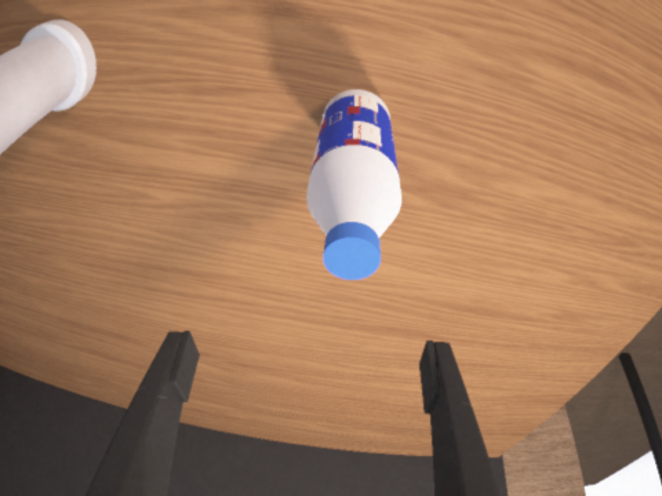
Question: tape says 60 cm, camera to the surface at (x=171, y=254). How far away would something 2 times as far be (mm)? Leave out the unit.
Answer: 1200

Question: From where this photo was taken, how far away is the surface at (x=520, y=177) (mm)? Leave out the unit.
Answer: 475

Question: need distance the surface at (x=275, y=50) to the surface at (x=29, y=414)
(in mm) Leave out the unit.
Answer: 1186

